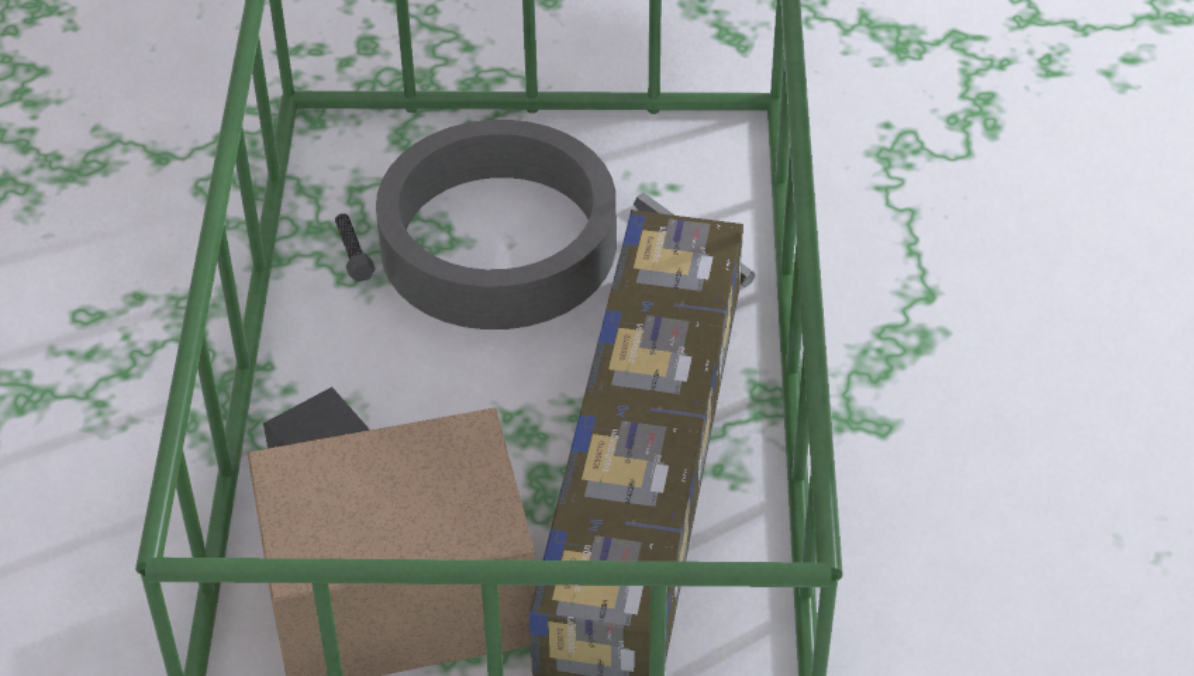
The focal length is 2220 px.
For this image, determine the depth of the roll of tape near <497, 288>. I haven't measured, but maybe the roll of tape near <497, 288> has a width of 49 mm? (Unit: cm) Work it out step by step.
Real size ≈ 9.2 cm
Edges: (378, 224), (616, 224)
Apparent size = 616 − 378 = 238 px
Depth = focal length × real size ÷ apparent size = 2220 × 9.2 ÷ 238 = 85.8 cm
